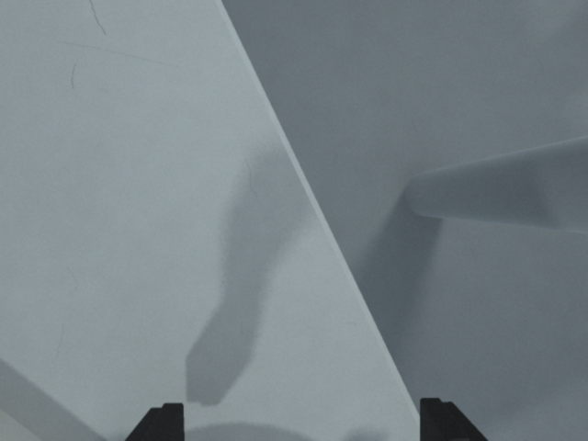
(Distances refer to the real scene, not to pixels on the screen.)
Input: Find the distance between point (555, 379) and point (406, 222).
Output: 44.6cm
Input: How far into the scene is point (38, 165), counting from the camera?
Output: 14.2cm
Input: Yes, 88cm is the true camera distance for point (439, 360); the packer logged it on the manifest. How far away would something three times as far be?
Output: 264cm
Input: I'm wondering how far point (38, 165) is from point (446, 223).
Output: 82.2cm
